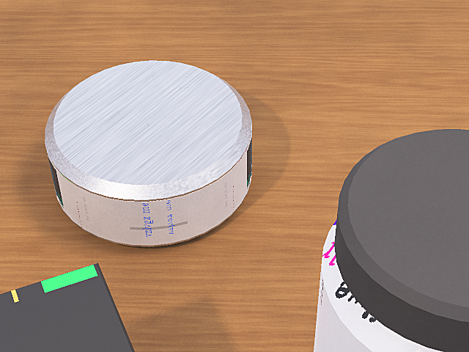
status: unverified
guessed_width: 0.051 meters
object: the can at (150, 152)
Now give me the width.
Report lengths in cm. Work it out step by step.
Depth ≈ 36.4 cm
Endpoints: (47, 154), (251, 154)
Size in pixels = 251 − 47 = 204 px
Focal length ≈ 910 px
Physical size = depth × size in pixels ÷ focal length = 36.4 × 204 ÷ 910 = 8.2 cm
